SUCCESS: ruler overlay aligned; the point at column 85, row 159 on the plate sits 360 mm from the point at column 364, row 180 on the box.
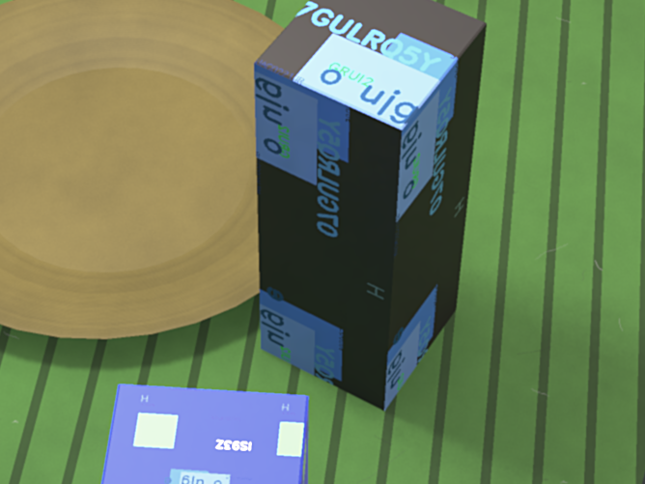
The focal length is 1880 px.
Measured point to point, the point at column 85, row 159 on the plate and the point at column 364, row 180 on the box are 360 mm apart.
